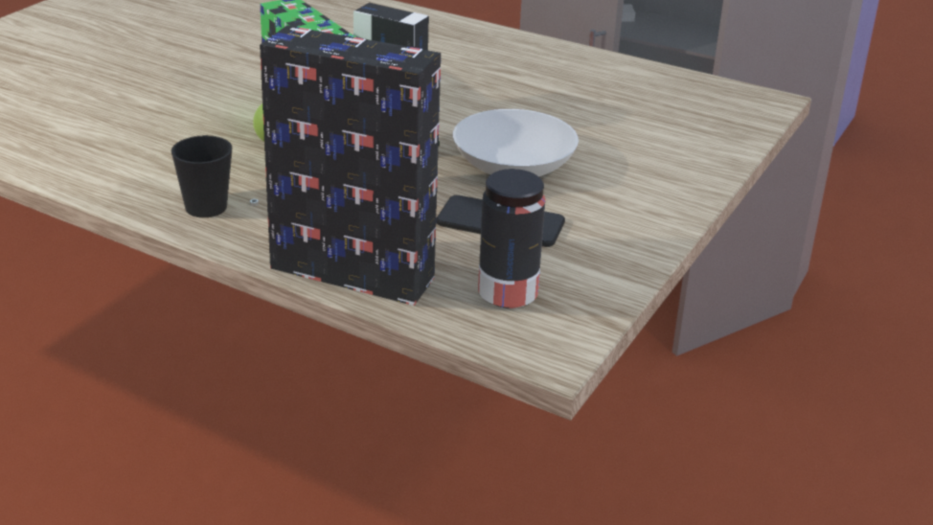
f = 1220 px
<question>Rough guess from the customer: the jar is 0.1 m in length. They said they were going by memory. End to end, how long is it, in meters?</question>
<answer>0.15 m</answer>
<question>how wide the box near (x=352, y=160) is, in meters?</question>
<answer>0.19 m</answer>
